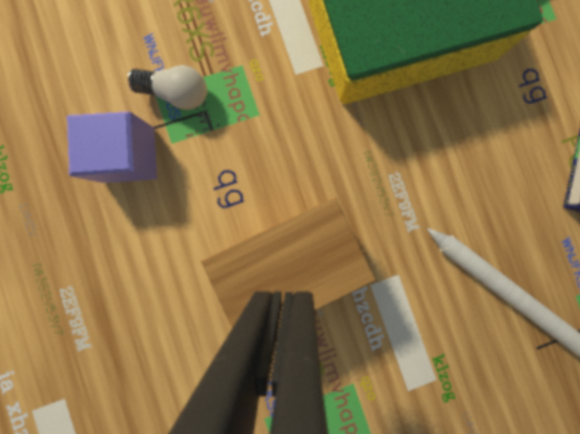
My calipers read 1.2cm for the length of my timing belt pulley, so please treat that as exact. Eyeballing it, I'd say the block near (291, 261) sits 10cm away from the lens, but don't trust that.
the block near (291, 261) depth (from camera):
13.8cm
